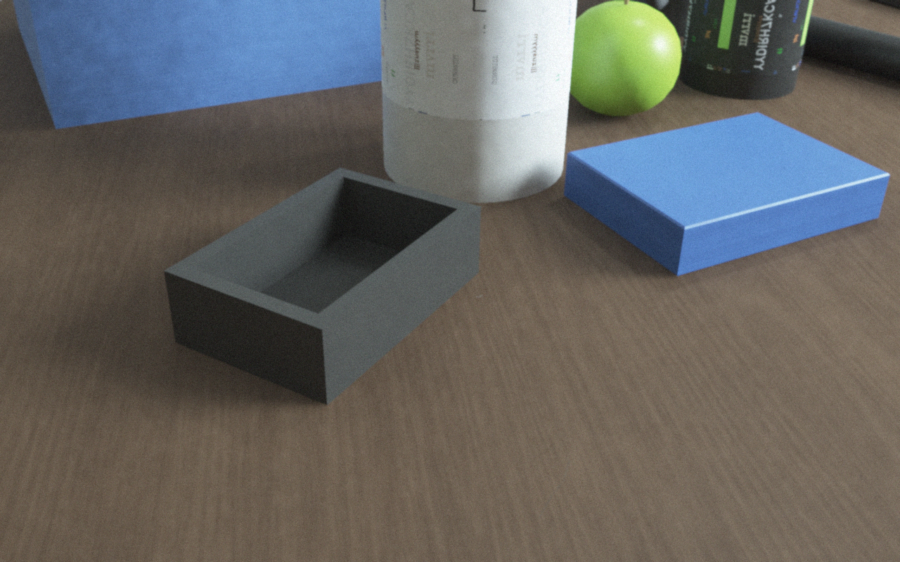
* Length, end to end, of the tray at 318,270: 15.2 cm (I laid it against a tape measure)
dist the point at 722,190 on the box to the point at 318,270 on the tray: 22.9 cm
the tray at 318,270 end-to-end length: 15.2 cm
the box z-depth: 54.1 cm
